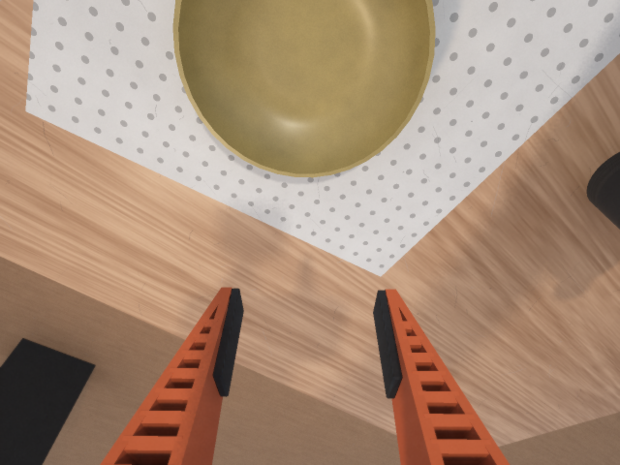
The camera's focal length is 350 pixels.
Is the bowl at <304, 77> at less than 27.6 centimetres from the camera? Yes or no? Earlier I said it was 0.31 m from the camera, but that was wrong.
yes
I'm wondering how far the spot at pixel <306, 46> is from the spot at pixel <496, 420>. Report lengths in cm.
64.4 centimetres
